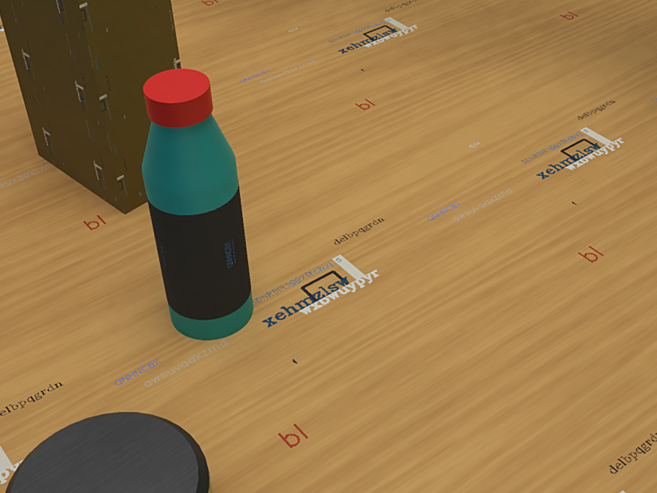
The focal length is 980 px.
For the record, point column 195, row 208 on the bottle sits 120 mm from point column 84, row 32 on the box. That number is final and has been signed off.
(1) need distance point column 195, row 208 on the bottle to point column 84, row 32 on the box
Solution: 120 mm
